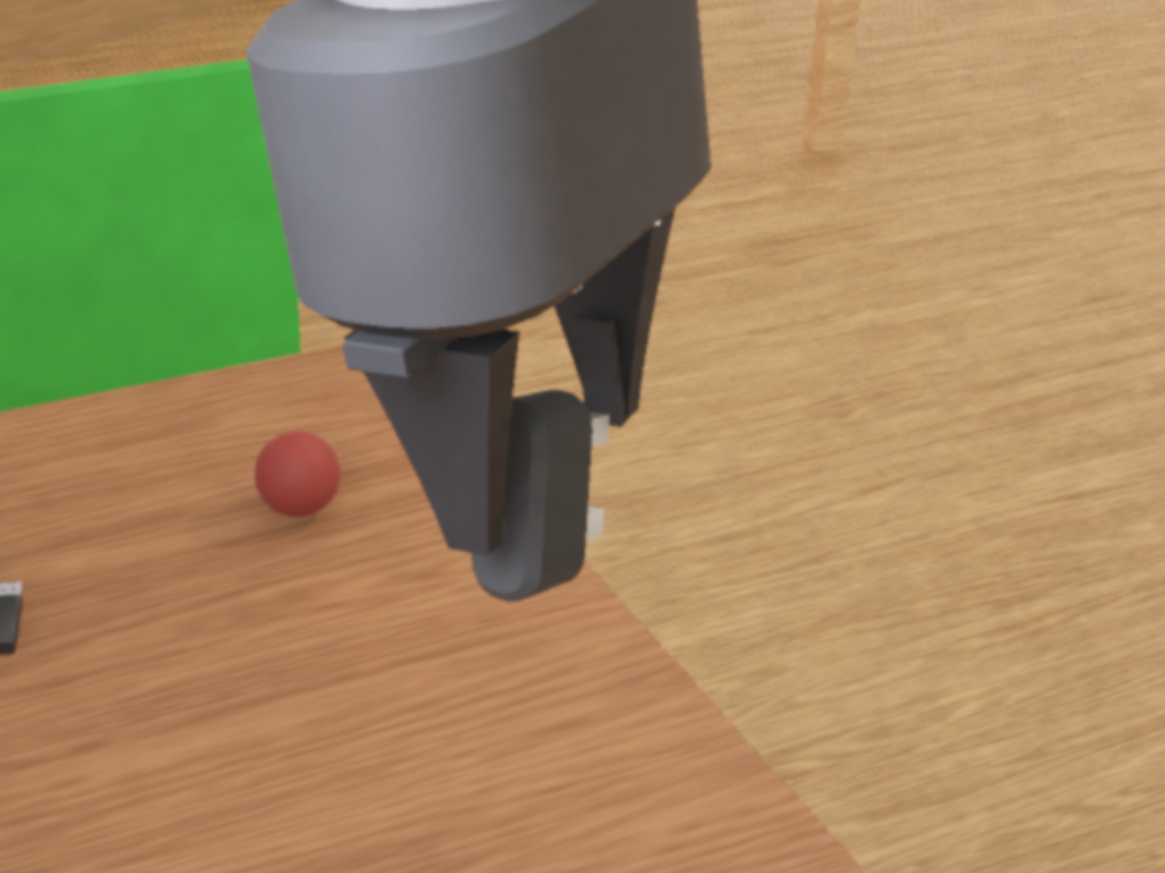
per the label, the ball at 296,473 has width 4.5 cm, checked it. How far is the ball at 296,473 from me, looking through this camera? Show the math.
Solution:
Real span = 4.5 cm, as given
Endpoints: (255, 472), (340, 472)
Span in the image = 340 − 255 = 85 px
Focal length ≈ 1780 px
Distance from the camera = focal length × real span ÷ span in the image = 1780 × 4.5 ÷ 85 = 94.2 cm
